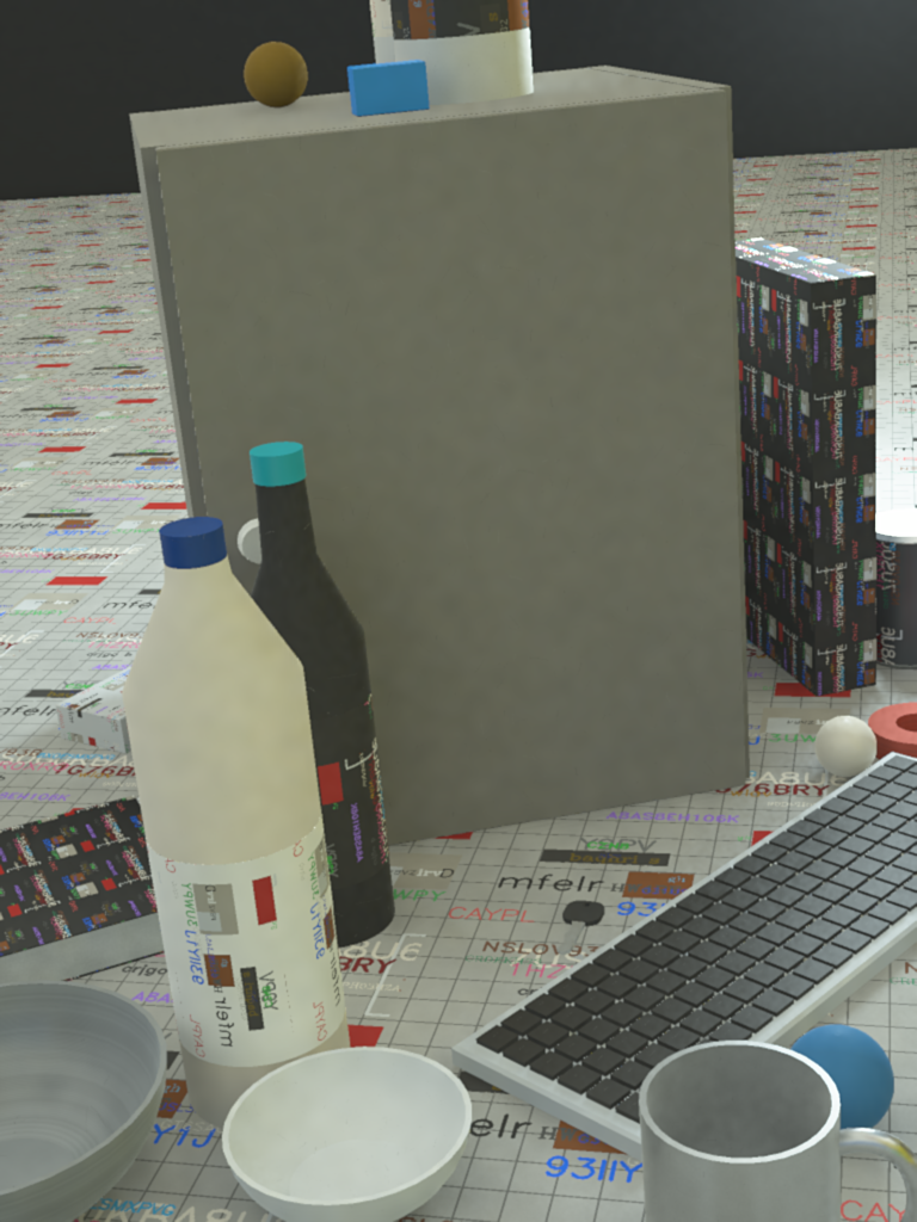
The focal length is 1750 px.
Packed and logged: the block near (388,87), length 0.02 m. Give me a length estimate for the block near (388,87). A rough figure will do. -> 0.02 m
